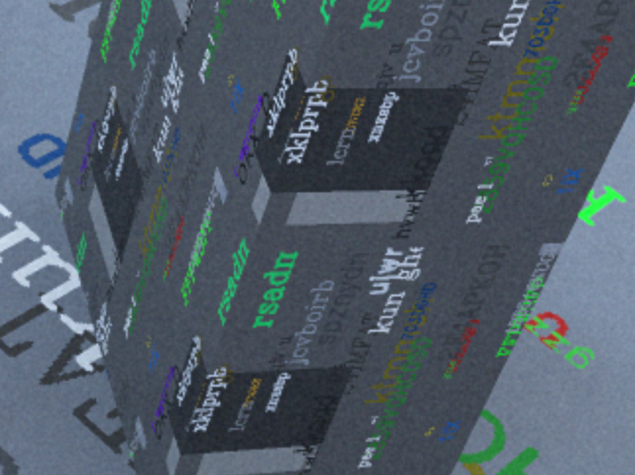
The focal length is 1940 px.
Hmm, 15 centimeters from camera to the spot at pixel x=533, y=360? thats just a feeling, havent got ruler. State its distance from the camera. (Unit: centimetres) 42
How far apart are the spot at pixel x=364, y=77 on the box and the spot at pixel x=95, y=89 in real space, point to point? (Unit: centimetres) 11
